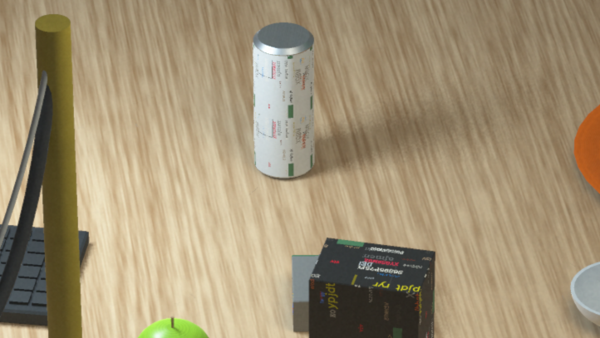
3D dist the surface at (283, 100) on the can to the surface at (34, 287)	0.3 m
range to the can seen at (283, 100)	3.7 m
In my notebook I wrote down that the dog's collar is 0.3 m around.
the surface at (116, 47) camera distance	4 m
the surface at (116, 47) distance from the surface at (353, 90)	0.2 m
